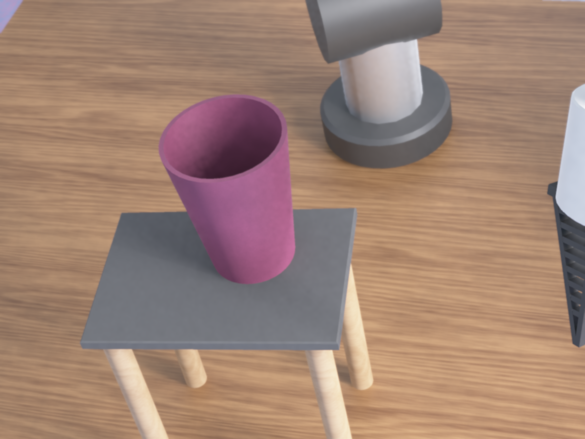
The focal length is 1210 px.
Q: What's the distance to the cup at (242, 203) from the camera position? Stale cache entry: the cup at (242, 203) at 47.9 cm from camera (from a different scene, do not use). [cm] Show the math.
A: True size ≈ 11.7 cm
Endpoints: (203, 100), (286, 266)
Apparent size = √((286 - 203)² + (266 - 100)²) = 186 px
Distance = focal length · true size / apparent size = 1210 · 11.7 / 186 = 76.1 cm
